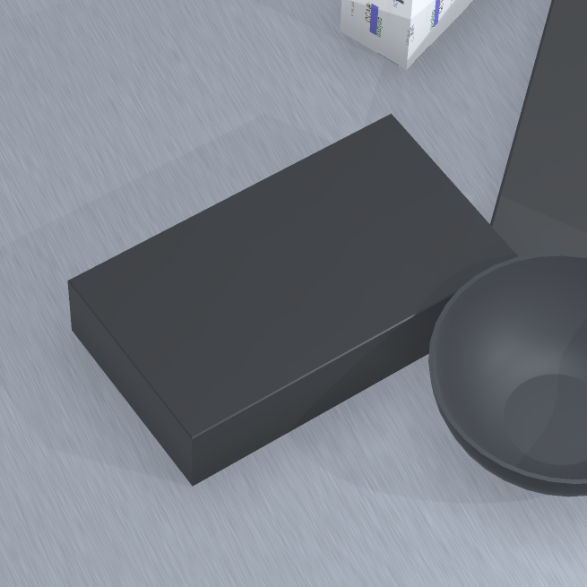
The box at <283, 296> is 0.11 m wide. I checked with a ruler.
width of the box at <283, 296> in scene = 0.11 m.
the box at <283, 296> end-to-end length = 0.19 m.
